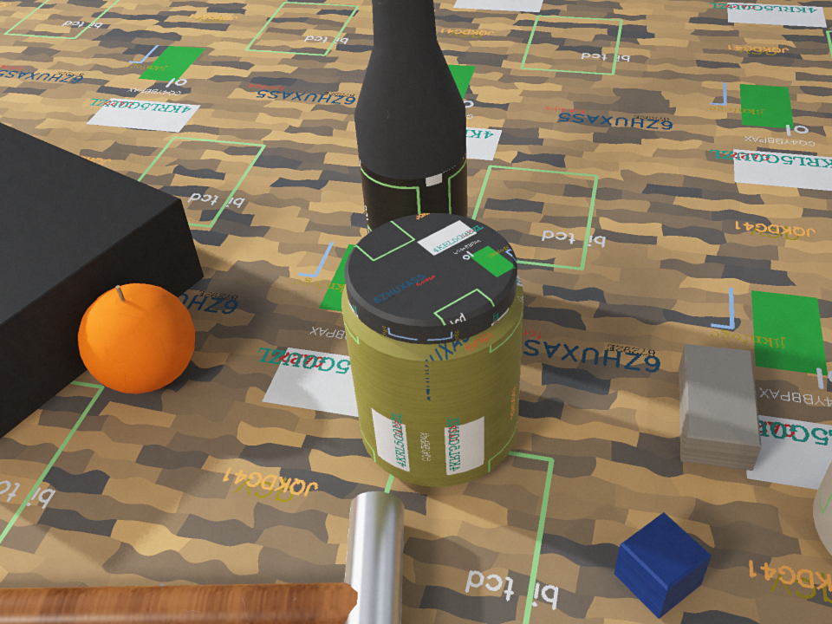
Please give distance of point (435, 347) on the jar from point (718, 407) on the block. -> Around 17 centimetres.
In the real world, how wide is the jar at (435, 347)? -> Around 8.2 centimetres, I'd say.
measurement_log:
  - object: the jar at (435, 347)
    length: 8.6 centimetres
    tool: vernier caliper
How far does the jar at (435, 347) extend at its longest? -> Using the given value, 8.6 centimetres.
